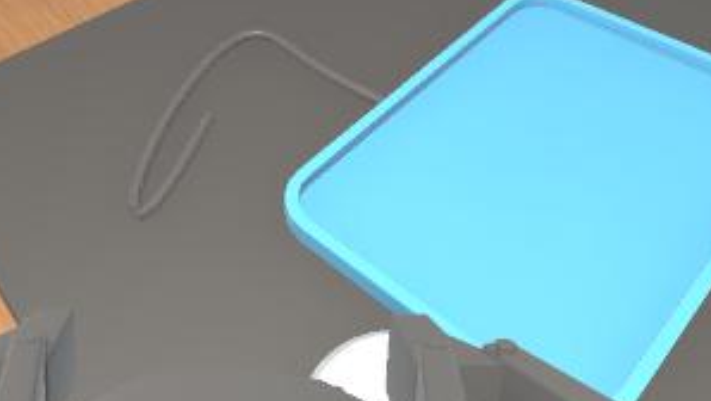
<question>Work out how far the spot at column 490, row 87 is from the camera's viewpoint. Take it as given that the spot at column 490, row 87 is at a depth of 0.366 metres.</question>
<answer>0.366 metres.</answer>
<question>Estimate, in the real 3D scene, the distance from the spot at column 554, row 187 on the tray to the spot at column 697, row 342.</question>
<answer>Roughly 0.08 metres.</answer>
